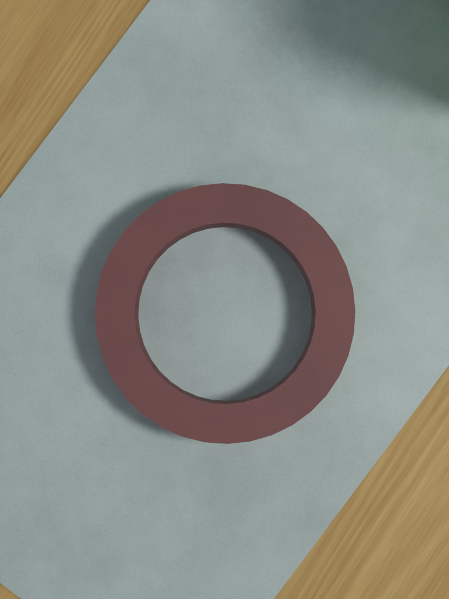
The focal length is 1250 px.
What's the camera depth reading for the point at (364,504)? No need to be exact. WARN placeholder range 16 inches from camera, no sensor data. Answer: About 21 inches.
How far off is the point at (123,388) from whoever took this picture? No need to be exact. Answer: About 21 inches.
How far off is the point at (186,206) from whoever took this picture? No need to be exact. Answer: About 21 inches.
